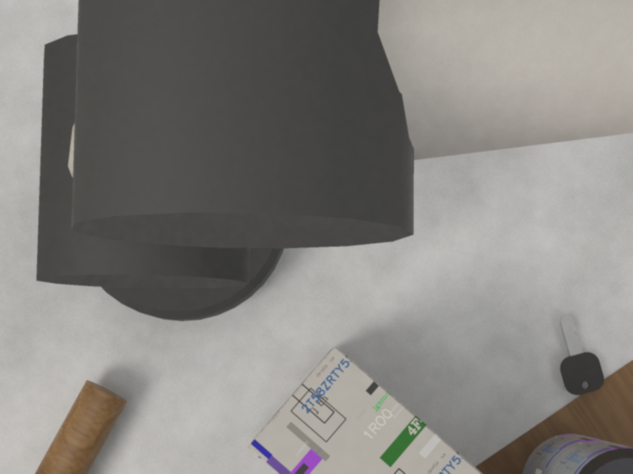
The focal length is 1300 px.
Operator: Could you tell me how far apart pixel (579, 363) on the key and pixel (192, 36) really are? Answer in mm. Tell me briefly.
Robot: Roughly 461mm in a straight line.
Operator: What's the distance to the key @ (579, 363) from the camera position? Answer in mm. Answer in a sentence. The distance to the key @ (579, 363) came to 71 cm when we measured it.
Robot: That's 710mm.
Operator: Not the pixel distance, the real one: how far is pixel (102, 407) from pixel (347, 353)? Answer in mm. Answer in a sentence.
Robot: I get 135mm.
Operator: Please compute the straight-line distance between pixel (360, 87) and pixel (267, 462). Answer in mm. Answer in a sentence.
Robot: It comes to 339mm.
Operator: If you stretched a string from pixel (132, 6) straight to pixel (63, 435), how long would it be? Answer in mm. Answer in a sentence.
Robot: It comes to 420mm.
